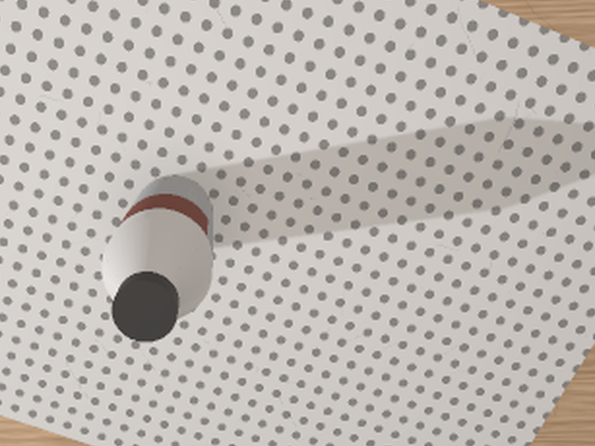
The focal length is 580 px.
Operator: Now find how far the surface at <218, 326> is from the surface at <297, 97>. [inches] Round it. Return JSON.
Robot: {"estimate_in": 7}
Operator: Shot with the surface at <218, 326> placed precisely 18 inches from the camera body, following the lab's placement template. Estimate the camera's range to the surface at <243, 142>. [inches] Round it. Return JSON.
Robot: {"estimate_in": 17}
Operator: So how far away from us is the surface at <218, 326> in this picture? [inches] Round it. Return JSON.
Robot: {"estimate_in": 18}
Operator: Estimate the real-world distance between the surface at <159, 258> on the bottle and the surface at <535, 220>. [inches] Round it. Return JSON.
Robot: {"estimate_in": 12}
